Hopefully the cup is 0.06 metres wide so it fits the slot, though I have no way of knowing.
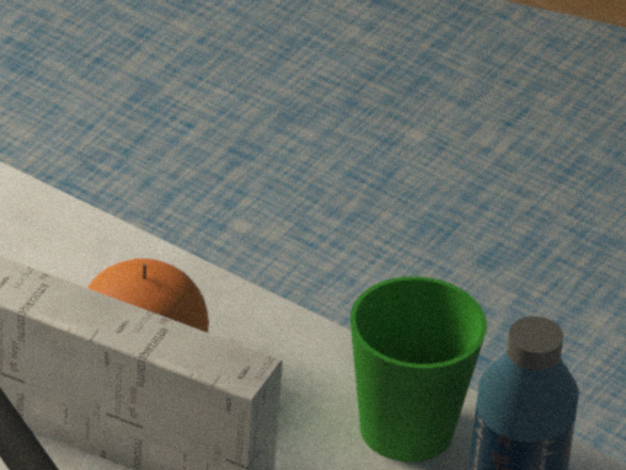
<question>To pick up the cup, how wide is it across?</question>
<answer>Roughly 0.07 metres.</answer>
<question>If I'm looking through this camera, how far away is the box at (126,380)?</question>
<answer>That's 2.23 metres.</answer>
